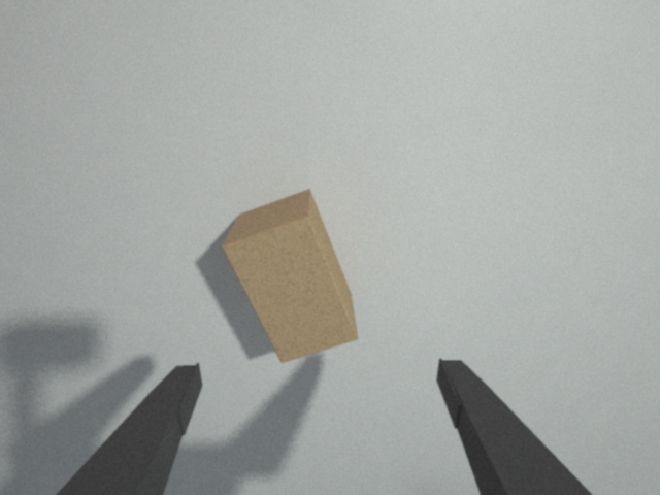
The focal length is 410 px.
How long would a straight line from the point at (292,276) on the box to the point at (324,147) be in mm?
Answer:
Approximately 84 millimeters.
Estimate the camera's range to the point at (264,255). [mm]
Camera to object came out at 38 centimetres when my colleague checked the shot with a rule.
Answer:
The camera is 380 millimeters from the point at (264,255).
